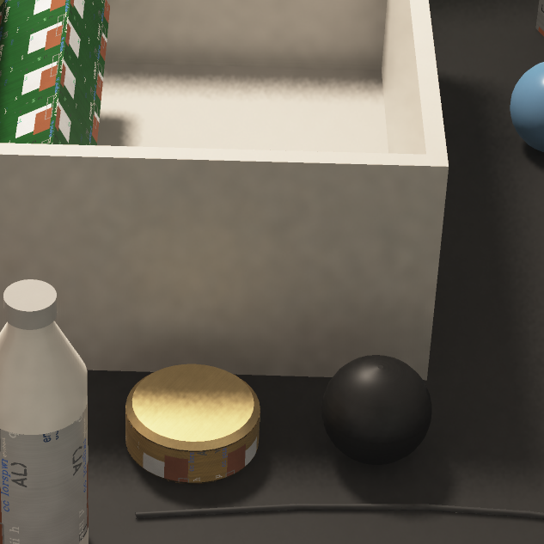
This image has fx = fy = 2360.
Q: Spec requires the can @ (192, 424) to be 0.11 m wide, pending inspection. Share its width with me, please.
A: approximately 0.08 m
